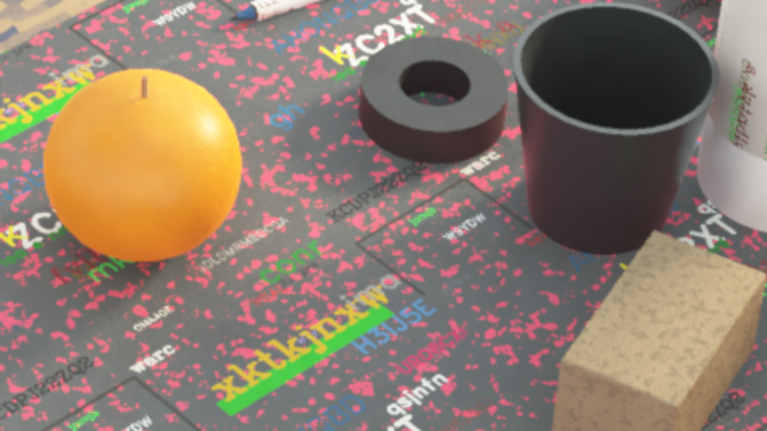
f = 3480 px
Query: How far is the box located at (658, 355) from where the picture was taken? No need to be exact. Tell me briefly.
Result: I'd estimate 5 ft.
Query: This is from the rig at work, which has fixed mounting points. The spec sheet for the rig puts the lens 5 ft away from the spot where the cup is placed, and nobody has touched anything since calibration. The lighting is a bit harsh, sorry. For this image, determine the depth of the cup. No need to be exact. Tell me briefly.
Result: It's 5 ft away.
